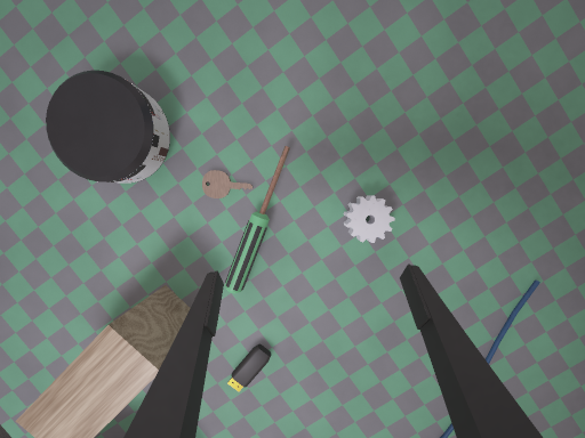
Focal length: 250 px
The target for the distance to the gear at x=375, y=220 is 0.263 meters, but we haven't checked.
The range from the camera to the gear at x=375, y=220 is 0.216 meters.
